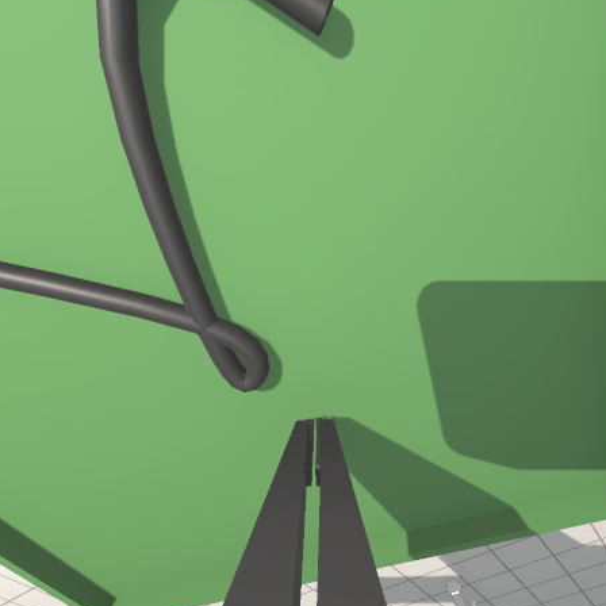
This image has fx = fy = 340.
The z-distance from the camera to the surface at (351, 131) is 7 cm.
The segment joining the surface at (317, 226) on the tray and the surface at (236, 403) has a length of 6 cm.
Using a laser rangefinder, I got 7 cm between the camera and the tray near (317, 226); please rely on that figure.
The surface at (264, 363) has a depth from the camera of 8 cm.
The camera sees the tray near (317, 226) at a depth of 7 cm.
